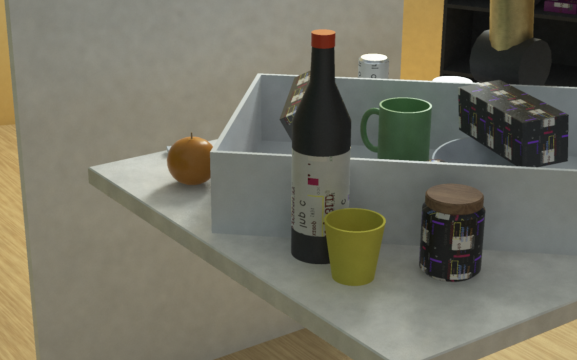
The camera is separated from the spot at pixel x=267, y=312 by 2.4m.
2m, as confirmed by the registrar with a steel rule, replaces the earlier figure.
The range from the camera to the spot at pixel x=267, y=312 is 2m.
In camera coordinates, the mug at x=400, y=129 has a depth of 1.4m.
